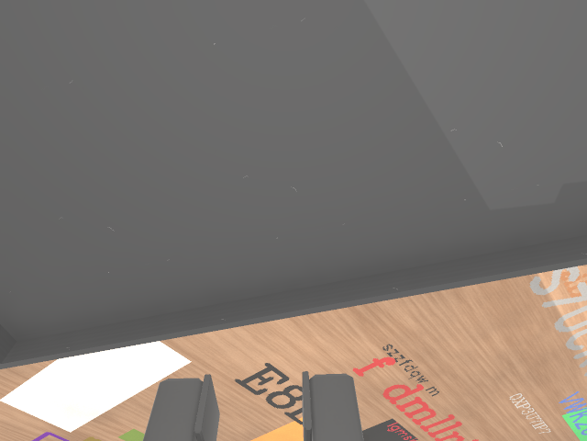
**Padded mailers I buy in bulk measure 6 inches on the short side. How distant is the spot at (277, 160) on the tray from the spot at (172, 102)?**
1.5 inches

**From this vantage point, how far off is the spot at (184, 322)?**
6.6 inches

